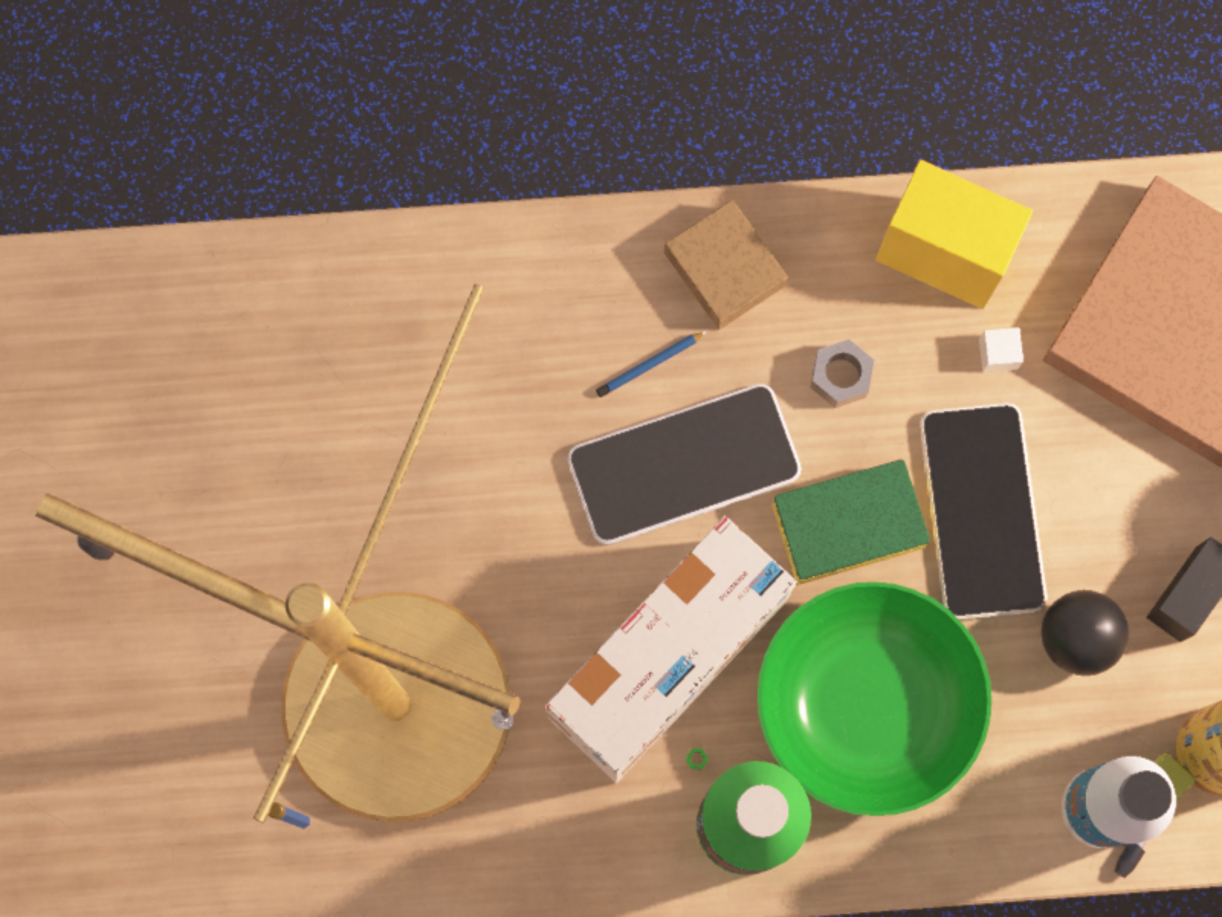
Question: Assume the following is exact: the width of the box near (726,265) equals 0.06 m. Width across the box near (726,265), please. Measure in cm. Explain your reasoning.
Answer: Physical size = 6.0 cm (given)
No estimate is needed, so the answer is 6.0 cm.
